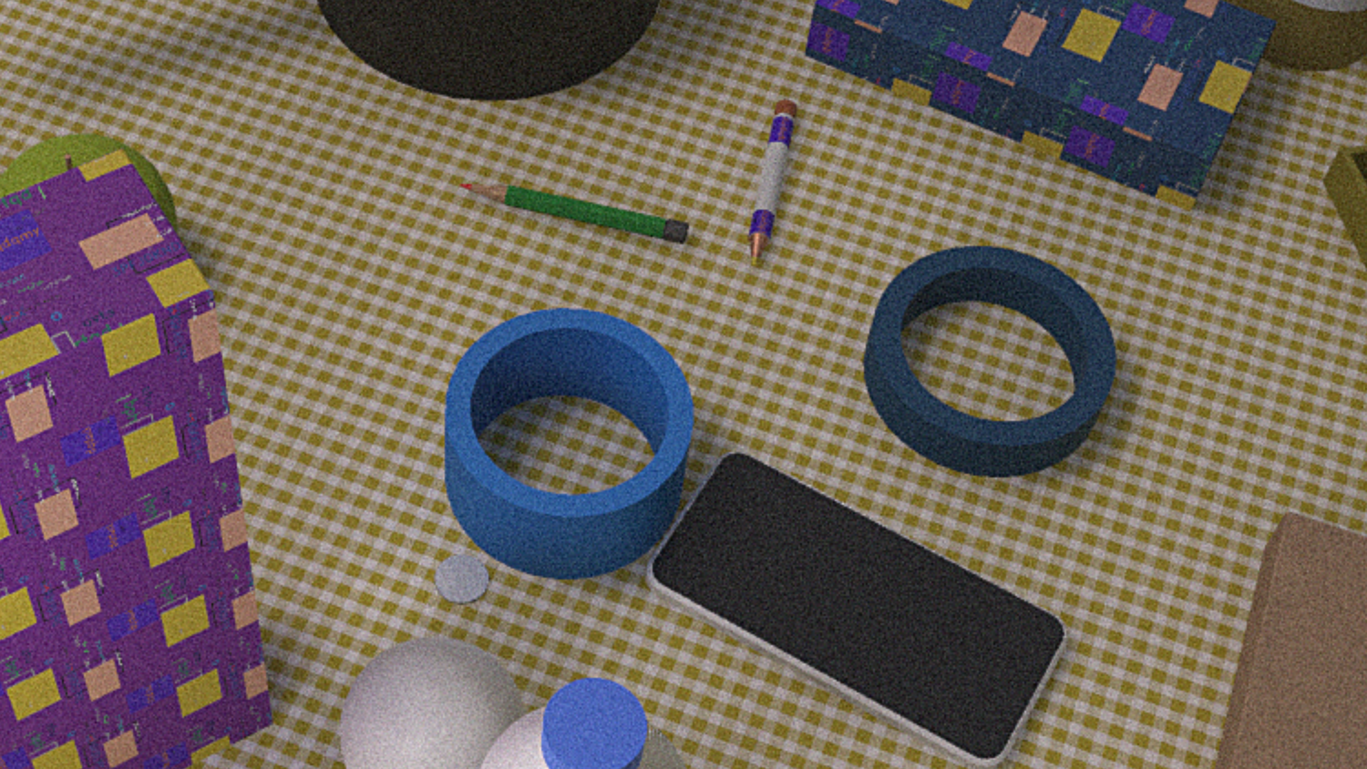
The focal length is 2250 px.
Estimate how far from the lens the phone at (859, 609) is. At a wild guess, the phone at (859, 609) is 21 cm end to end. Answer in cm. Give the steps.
Actual span ~ 15.1 cm
Edge pixels: (682, 511), (1034, 703)
Apparent span = sqrt((1034 - 682)**2 + (703 - 511)**2) = 401 px
Distance from the camera = focal length * actual span / apparent span = 2250 * 15.1 / 401 = 84.7 cm
